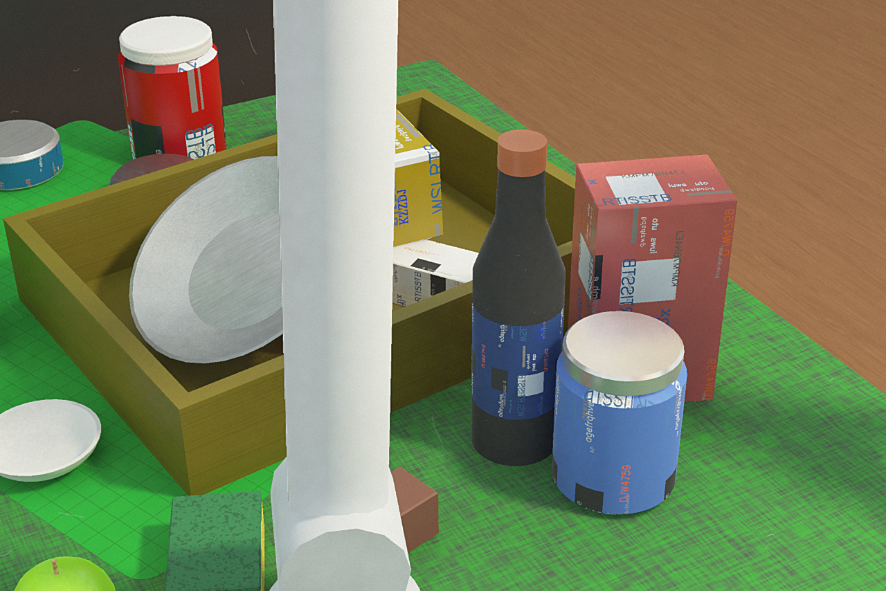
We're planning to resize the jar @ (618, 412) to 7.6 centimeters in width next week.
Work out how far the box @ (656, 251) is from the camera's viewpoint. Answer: Close to 94.4 centimeters.
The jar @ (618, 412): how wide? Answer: Around 8 centimeters across.
